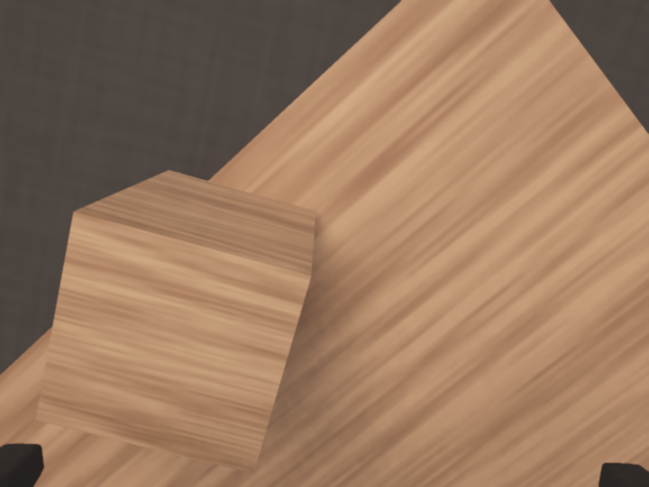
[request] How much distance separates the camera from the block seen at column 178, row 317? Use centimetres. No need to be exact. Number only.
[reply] 12
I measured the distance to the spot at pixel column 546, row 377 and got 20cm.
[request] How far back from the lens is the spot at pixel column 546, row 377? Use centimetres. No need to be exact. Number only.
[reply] 20
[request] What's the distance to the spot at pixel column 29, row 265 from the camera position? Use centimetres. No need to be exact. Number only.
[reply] 19
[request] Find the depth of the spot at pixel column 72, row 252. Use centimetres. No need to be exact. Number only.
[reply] 11
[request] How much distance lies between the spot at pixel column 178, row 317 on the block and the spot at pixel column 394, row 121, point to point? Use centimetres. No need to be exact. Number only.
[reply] 10
